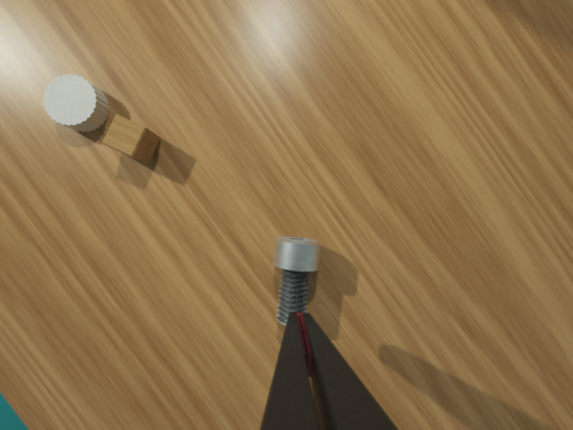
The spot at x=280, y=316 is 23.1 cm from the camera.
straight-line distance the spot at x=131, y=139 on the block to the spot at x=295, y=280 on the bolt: 19.4 cm
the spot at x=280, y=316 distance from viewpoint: 23.1 cm
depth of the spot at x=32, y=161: 25.1 cm
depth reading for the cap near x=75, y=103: 23.6 cm
